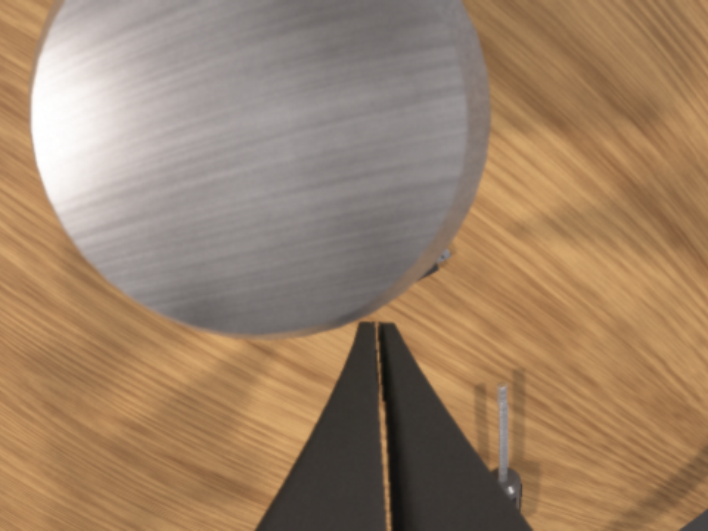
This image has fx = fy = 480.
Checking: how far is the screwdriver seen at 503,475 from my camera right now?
24.8 cm
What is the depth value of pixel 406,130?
5.5 cm
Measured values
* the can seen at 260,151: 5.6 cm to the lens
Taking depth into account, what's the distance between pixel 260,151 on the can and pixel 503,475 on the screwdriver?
25.2 cm
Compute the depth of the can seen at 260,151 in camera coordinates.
5.6 cm
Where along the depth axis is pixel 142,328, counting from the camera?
21.8 cm
